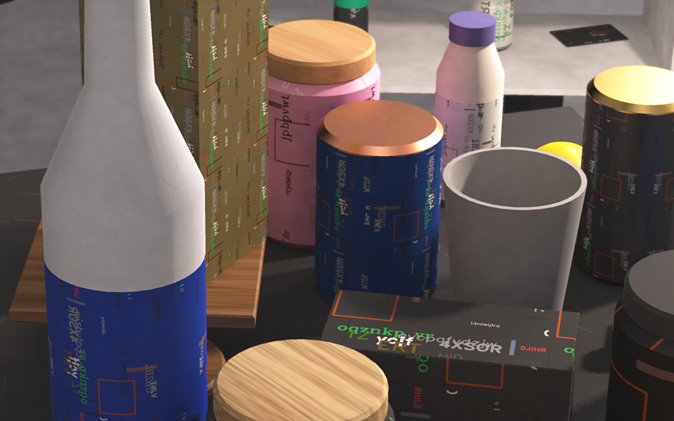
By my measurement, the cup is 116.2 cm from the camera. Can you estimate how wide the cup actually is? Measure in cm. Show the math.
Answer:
Depth = 116.2 cm (as stated)
Edge pixels: (445, 220), (577, 232)
Size in the image = √((577 - 445)² + (232 - 220)²) = 133 px
Focal length ≈ 2110 px
Actual size = depth × size in the image / focal length = 116.2 × 133 / 2110 = 7.3 cm
